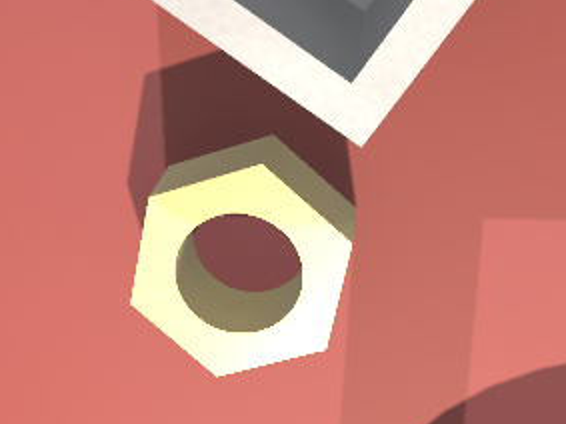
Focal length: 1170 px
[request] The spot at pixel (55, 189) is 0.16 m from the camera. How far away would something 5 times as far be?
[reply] Going by the figure you gave, it's 0.8 m.
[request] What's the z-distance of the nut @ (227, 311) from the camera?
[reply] The depth is 0.155 m.
